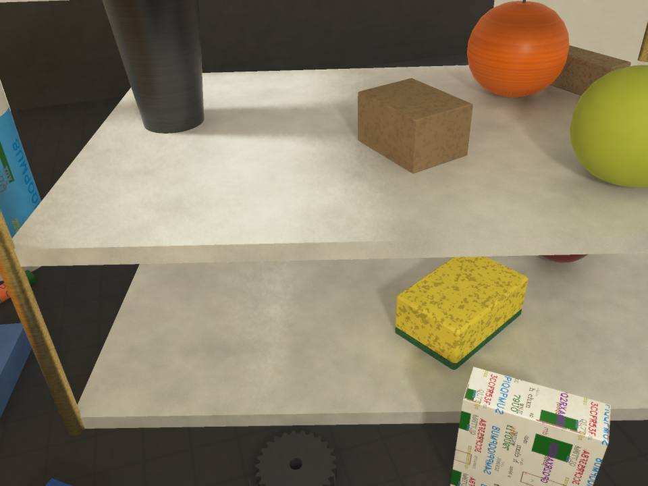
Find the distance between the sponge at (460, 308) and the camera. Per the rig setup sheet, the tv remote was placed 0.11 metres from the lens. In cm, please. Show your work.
Real span ~ 7.1 cm
Endpoints: (432, 271), (491, 339)
Span in the image = sqrt((491 - 432)**2 + (339 - 271)**2) = 90 px
Focal length ~ 600 px
Distance = focal length * real span / span in the image = 600 * 7.1 / 90 = 47.3 cm
